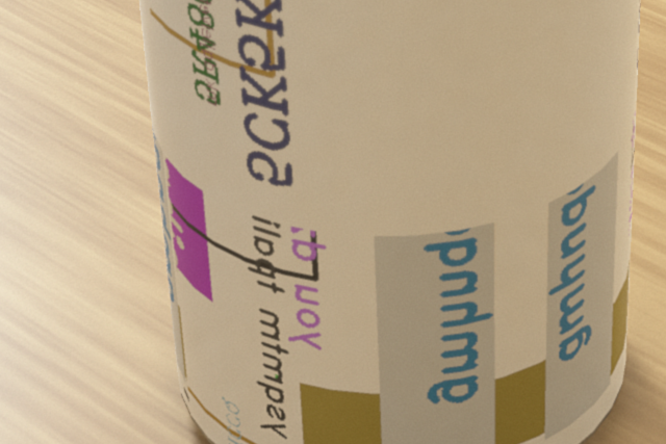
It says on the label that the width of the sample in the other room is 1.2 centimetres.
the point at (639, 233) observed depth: 40 centimetres.
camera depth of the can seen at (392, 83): 29.5 centimetres.
